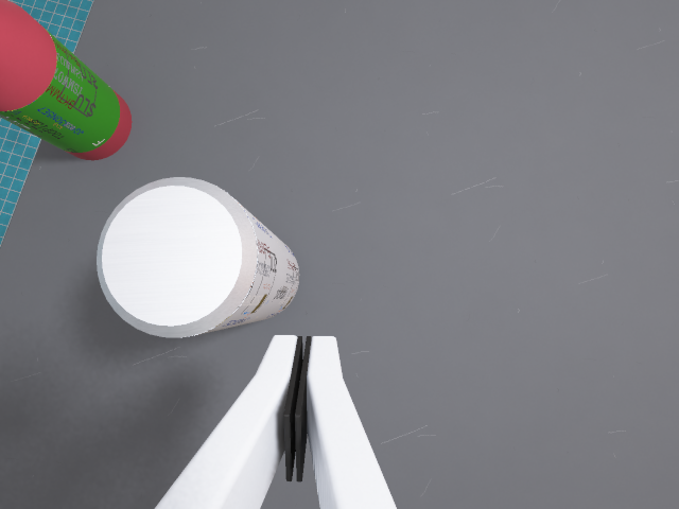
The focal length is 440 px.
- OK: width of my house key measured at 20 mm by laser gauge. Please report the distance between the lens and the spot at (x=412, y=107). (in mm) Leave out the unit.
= 283
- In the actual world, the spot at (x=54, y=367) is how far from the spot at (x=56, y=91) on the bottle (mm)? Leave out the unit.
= 162
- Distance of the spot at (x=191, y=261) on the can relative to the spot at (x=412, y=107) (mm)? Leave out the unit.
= 196
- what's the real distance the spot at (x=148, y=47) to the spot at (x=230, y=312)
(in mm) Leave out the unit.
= 234
